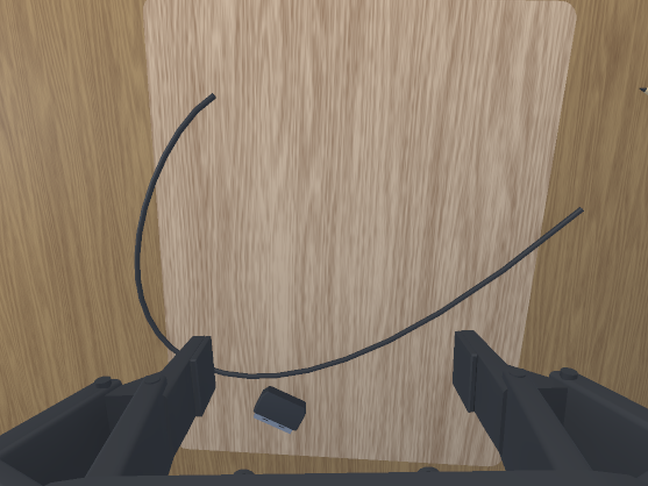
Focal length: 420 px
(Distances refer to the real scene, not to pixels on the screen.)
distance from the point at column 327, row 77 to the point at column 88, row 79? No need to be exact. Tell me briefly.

It's about 0.17 meters.

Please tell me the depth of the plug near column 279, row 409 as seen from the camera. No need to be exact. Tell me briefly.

Looks like 0.33 meters.

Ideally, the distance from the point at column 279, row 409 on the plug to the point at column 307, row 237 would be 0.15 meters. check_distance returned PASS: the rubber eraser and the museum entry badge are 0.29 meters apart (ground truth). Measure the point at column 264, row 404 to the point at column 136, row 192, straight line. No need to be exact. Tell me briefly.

Straight line: 0.19 meters.

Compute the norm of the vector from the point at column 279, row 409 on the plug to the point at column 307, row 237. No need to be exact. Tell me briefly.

It's about 0.14 meters.

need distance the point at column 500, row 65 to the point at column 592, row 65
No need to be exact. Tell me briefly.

approx 0.06 meters

